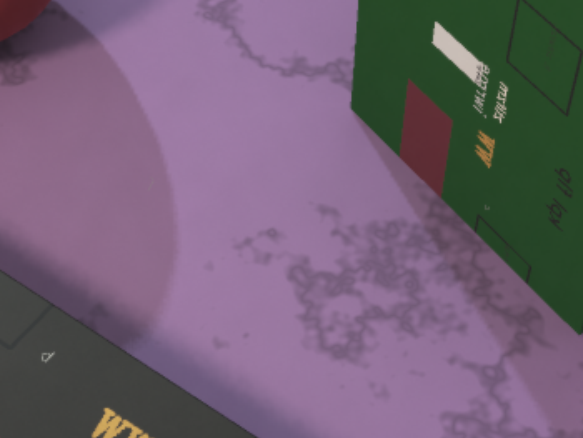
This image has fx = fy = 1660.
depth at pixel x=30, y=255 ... 47.2 cm
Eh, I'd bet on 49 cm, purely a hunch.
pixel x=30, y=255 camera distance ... 47.2 cm
